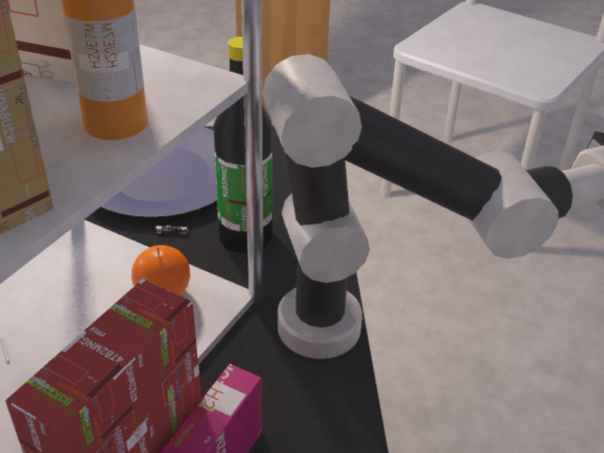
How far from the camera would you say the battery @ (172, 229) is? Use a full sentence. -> The battery @ (172, 229) sits 110cm from the camera.
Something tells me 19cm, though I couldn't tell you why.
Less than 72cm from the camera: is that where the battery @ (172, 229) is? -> No.
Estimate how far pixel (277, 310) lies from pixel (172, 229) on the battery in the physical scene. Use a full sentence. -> The 3D distance between pixel (172, 229) on the battery and pixel (277, 310) comes to 21cm.
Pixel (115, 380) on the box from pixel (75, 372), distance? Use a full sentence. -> As the crow flies, pixel (115, 380) on the box to pixel (75, 372) is 3cm.
